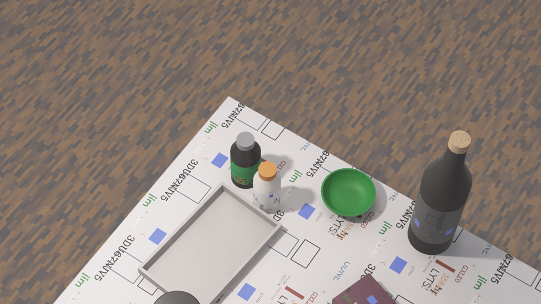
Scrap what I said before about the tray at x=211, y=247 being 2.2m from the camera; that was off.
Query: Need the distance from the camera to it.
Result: Roughly 1.7m from the viewpoint.
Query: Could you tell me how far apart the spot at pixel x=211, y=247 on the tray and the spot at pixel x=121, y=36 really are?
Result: They're about 1.4m apart.
